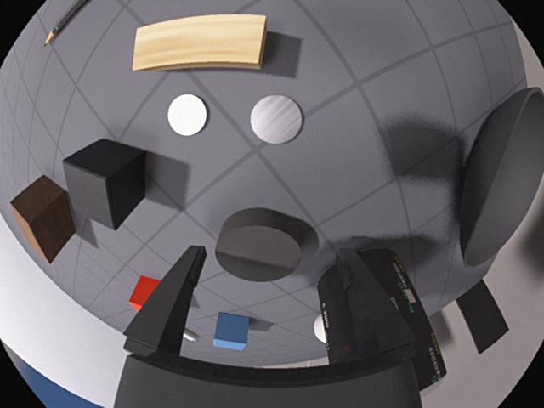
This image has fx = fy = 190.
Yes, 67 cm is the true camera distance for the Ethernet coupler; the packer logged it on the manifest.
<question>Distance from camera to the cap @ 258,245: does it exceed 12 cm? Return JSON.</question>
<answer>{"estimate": false}</answer>
